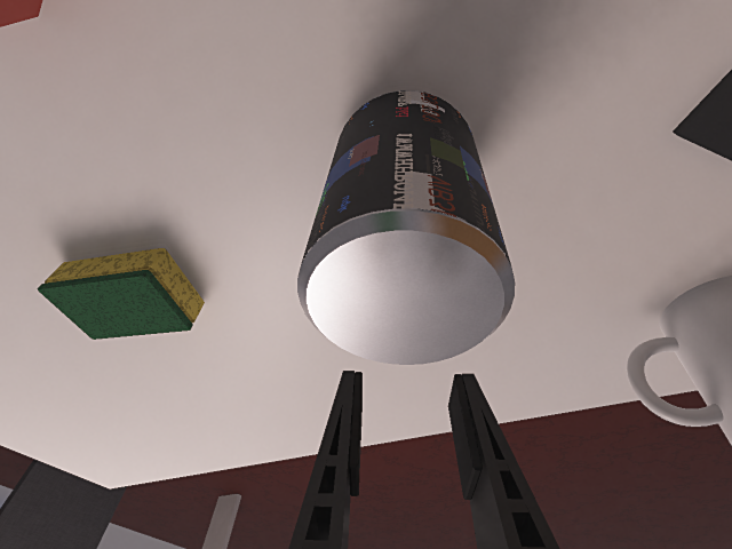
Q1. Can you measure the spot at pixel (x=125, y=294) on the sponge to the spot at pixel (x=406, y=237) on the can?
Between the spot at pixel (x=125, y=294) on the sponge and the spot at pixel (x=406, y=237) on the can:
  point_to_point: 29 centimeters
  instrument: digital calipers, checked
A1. 29 centimeters

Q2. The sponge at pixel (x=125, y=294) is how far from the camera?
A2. 32.6 centimeters

